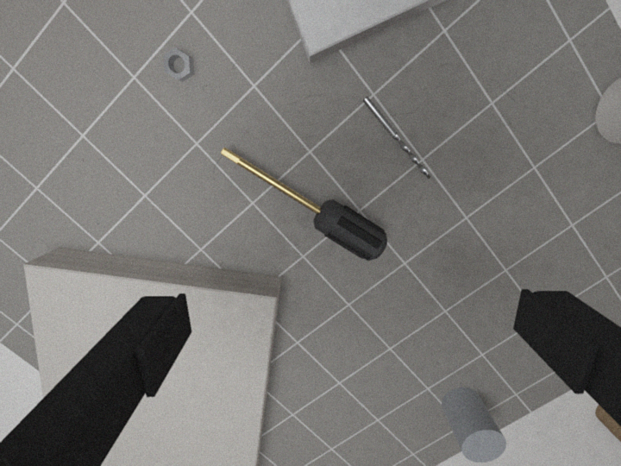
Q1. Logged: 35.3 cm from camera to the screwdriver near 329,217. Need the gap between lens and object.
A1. That's 35.3 cm.

